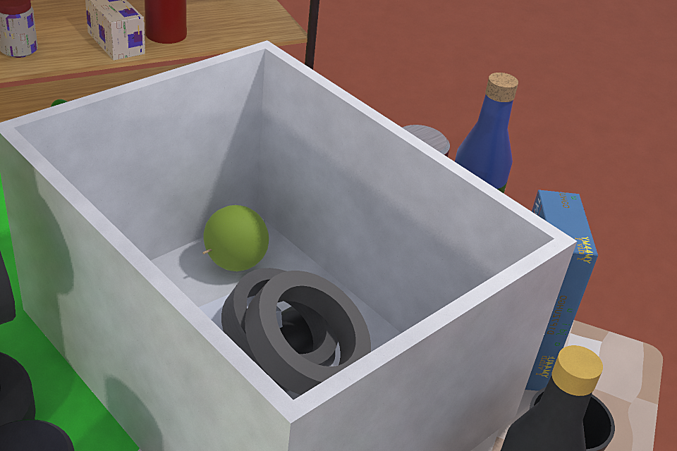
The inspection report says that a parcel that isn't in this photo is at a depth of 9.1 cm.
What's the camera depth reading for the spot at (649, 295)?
214.8 cm.
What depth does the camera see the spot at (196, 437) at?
66.4 cm.
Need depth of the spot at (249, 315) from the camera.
70.4 cm.
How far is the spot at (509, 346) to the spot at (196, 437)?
26.5 cm.
